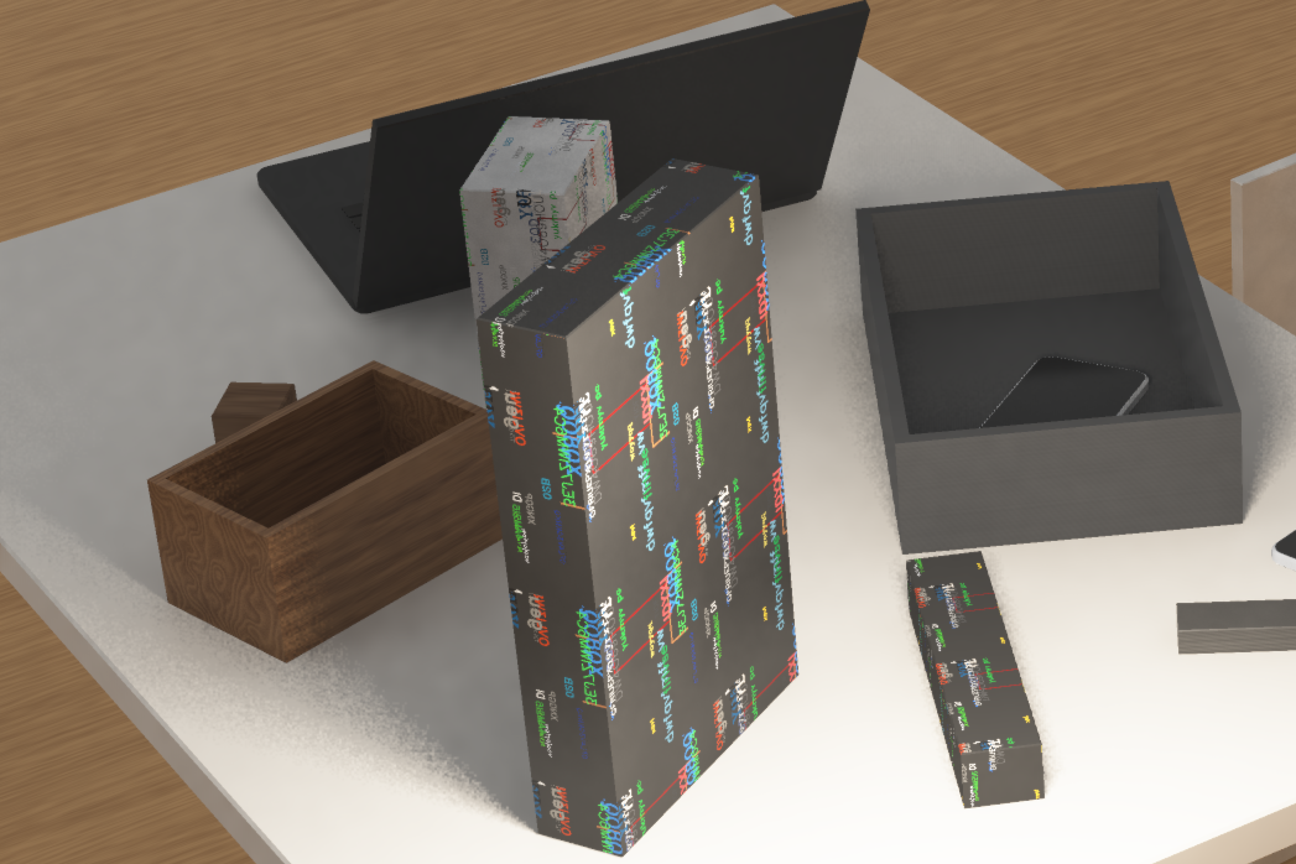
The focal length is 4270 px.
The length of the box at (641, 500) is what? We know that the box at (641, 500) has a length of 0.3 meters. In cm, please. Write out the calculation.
True size = 30.0 cm (as stated)
No estimate is needed, so the answer is 30.0 cm.
